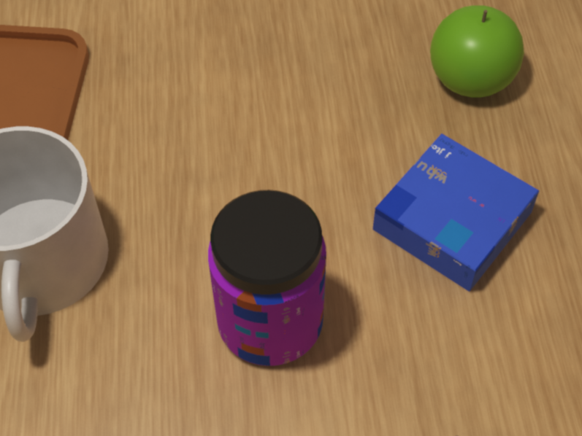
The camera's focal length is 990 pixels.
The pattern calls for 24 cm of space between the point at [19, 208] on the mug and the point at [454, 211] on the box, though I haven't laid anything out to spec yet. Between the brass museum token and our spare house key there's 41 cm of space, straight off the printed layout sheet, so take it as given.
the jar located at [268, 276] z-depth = 53.4 cm
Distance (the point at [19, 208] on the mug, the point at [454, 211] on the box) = 29.4 cm
